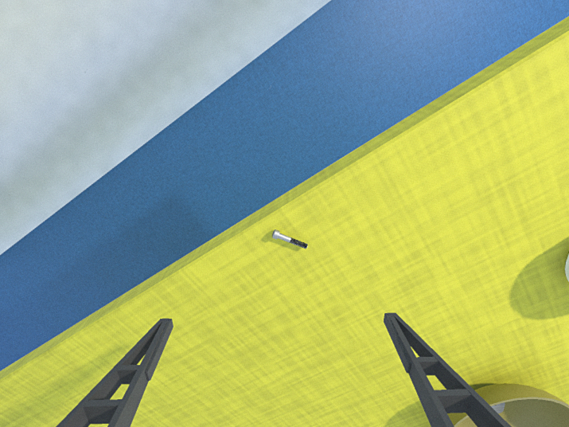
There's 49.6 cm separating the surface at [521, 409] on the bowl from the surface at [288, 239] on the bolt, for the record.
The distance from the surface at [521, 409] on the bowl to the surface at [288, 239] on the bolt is 49.6 cm.
